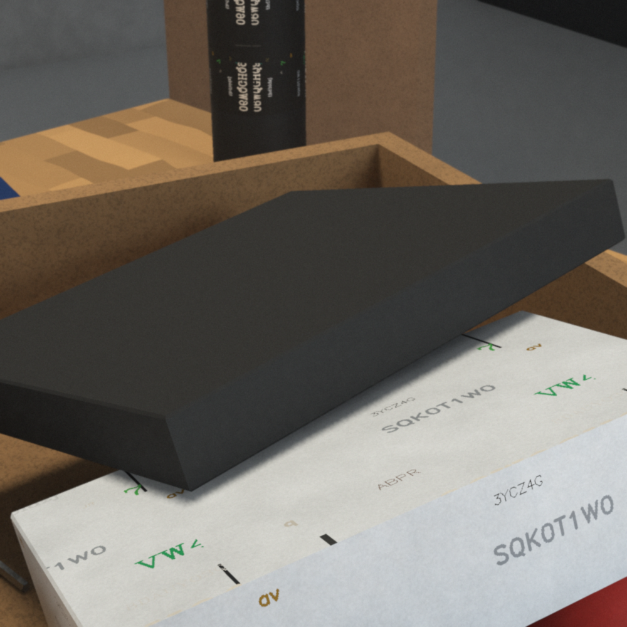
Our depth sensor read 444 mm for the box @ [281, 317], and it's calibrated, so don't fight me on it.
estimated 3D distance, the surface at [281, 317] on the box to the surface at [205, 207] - 263 mm.
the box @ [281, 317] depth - 444 mm.
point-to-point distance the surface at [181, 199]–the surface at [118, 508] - 322 mm.
